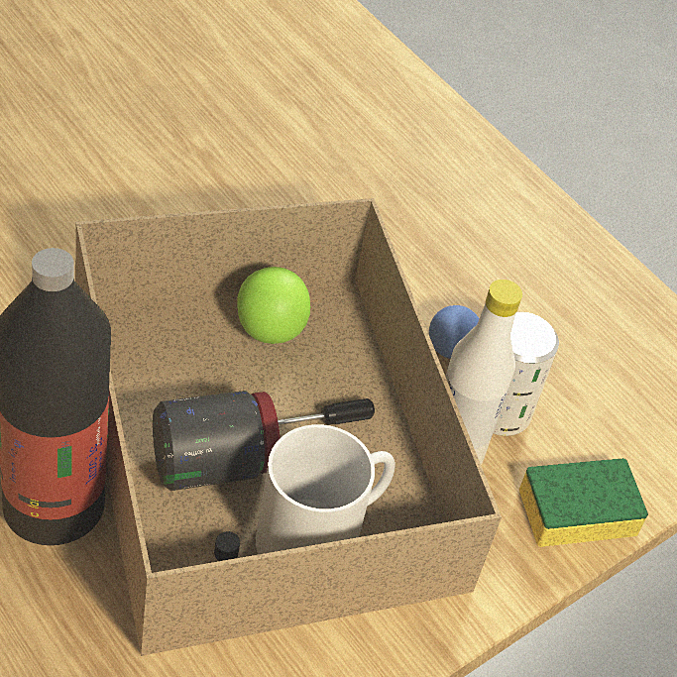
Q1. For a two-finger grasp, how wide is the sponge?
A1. 8 centimeters

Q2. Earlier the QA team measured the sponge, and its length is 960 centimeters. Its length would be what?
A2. About 11 centimeters, going by the photo. Is 960 centimeters a typo?

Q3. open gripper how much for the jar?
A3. 11 centimeters

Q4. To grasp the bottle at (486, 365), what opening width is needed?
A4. 6 centimeters

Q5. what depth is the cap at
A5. 123 centimeters

